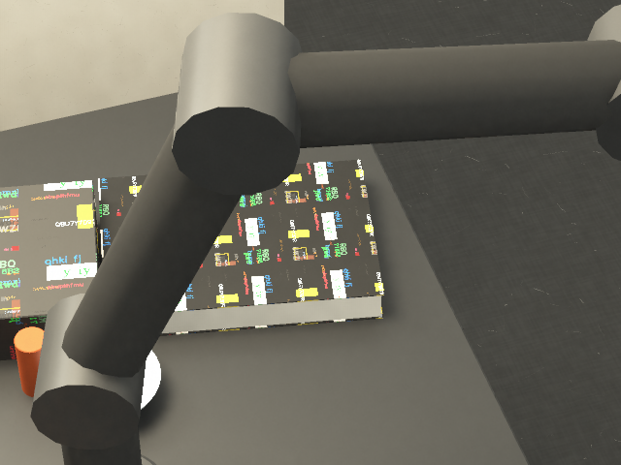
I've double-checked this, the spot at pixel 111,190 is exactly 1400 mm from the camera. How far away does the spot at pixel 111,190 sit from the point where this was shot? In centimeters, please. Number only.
140
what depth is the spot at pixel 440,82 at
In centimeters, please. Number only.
97.7
